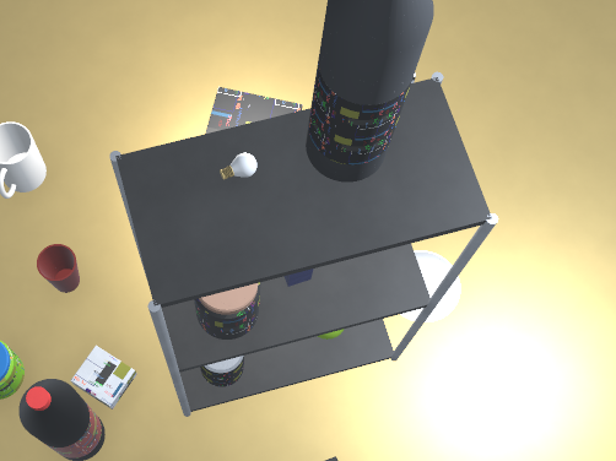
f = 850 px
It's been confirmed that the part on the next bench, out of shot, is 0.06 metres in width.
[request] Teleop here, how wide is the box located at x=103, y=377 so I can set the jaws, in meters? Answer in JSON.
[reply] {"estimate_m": 0.08}
